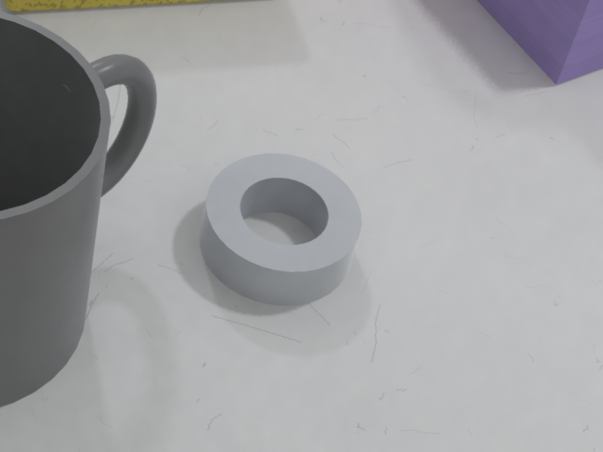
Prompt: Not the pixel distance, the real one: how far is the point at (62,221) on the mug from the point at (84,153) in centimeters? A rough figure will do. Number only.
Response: 5

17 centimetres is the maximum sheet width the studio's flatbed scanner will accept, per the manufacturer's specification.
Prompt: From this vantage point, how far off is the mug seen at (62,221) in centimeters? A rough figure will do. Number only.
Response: 51

